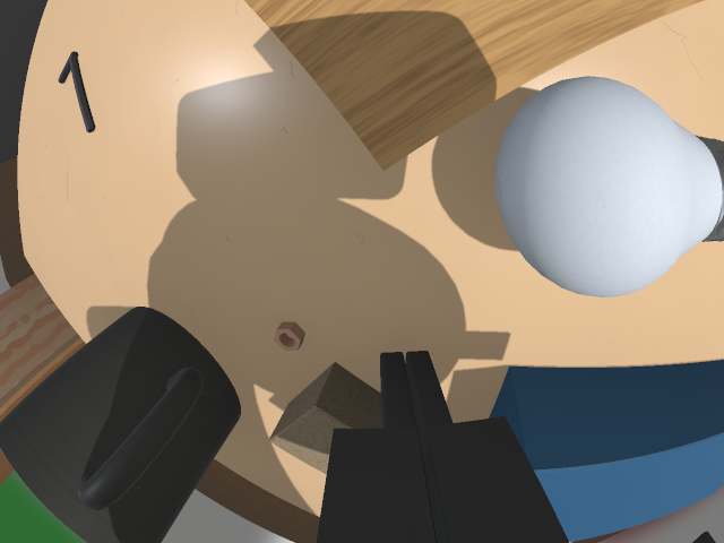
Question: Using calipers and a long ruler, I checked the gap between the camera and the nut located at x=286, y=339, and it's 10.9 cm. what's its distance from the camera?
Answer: 10.9 cm

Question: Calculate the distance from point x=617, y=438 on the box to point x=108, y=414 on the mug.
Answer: about 17.2 cm

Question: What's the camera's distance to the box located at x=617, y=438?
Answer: about 5.8 cm

